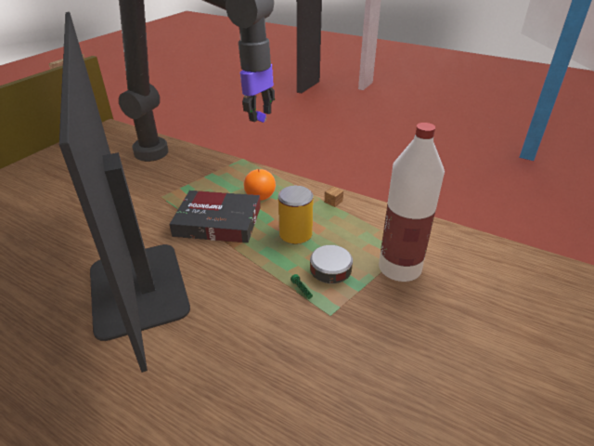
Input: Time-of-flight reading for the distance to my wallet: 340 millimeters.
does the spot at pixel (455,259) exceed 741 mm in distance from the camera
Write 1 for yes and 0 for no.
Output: 1
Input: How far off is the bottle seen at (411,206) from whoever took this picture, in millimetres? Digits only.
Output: 778
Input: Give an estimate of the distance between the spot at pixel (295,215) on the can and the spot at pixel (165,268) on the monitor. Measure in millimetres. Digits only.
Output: 286
